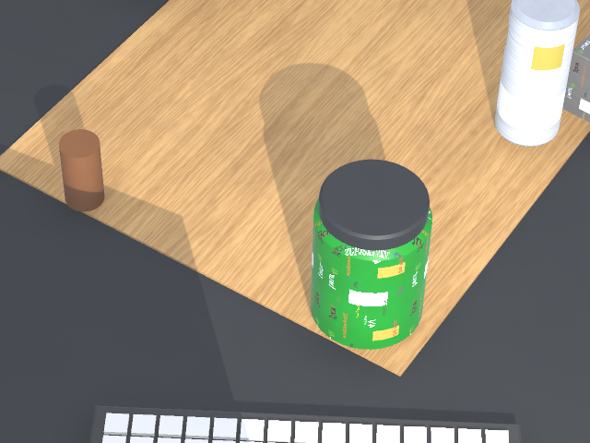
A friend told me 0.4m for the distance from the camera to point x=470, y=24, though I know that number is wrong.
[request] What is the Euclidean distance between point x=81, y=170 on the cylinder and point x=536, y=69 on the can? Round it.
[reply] Approximately 0.4m
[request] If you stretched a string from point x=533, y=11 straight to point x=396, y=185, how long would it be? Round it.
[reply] Approximately 0.2m
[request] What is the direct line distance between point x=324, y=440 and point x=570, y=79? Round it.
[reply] Approximately 0.4m
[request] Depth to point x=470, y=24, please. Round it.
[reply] Approximately 1.5m
